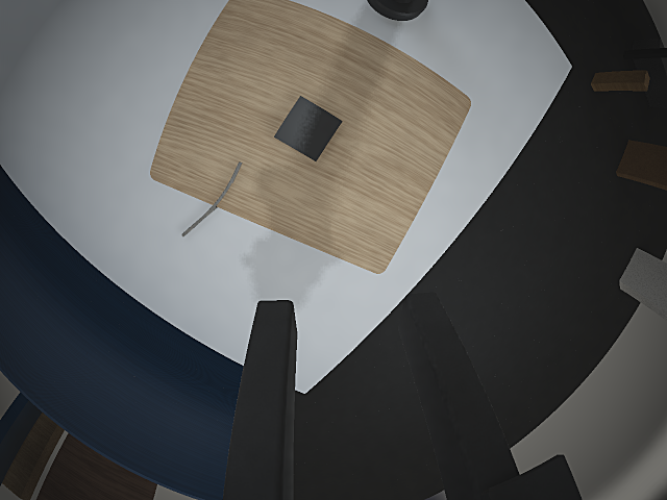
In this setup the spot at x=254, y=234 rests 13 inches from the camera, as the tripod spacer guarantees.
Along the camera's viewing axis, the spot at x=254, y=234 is 13 inches out.
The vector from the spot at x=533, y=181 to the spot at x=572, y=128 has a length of 18.8 inches.
